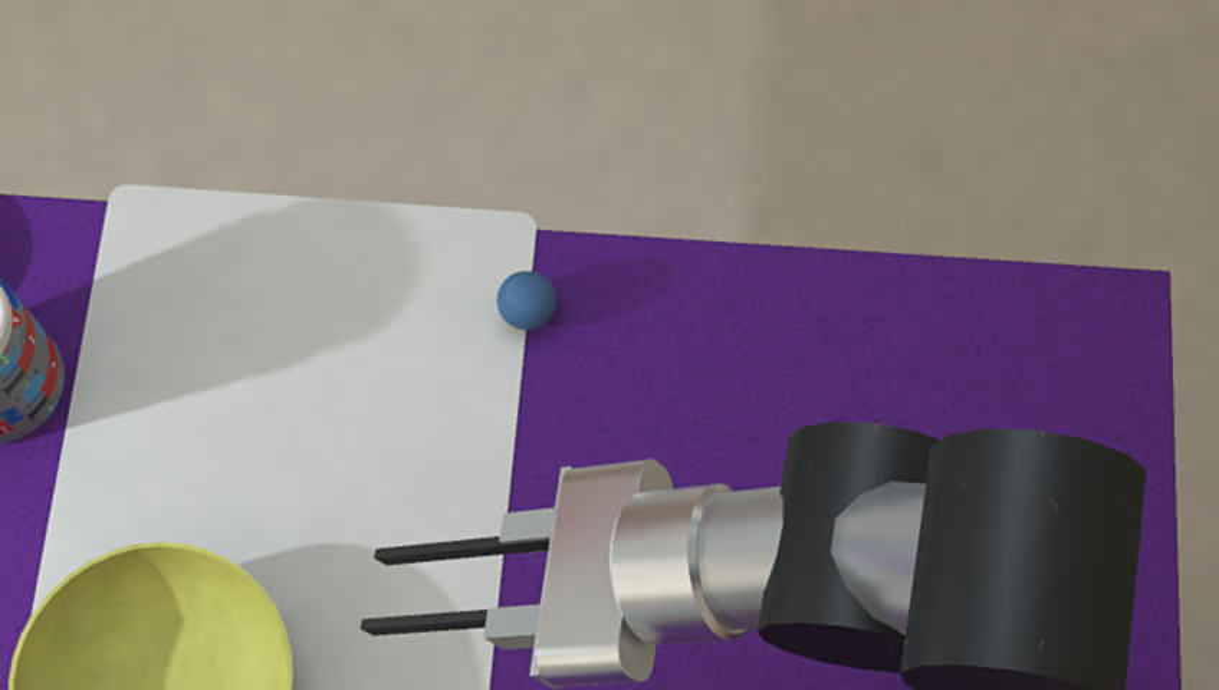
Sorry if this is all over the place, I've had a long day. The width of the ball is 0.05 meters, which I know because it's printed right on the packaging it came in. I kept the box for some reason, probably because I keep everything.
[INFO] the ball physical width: 0.05 meters
